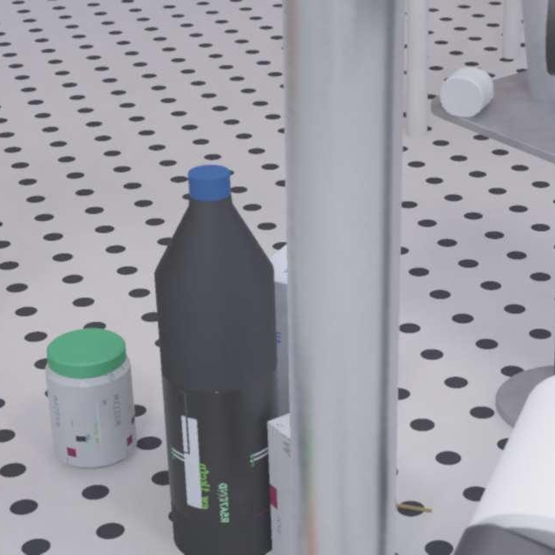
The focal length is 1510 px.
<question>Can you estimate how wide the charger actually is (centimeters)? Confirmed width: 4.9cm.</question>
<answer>4.9cm</answer>
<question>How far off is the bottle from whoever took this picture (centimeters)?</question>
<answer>It's 117.9cm away.</answer>
